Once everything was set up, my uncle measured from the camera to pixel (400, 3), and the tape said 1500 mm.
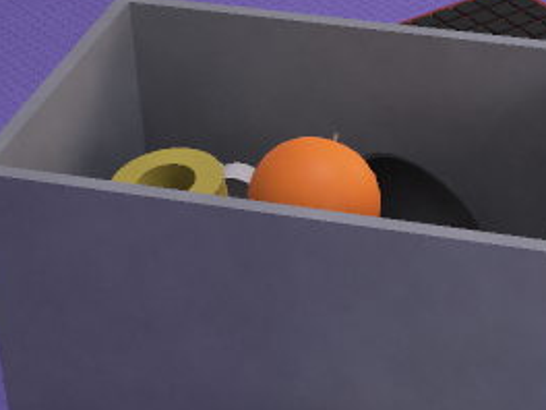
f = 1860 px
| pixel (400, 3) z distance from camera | 1500 mm |
